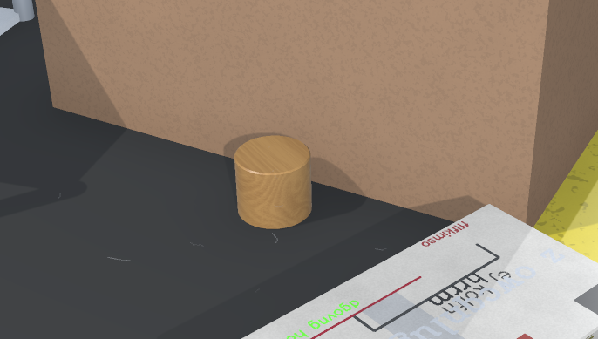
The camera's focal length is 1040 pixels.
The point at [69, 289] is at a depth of 19 in.
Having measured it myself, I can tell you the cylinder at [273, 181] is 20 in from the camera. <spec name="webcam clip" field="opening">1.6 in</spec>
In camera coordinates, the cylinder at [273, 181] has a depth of 20 in.
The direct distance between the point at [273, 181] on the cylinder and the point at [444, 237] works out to 3.8 in.
